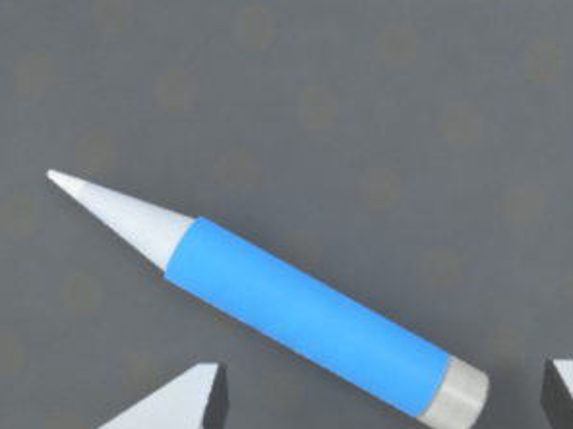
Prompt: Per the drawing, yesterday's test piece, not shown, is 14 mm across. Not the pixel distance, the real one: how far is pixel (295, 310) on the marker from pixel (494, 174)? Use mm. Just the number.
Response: 60

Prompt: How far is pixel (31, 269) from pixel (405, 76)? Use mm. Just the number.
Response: 106

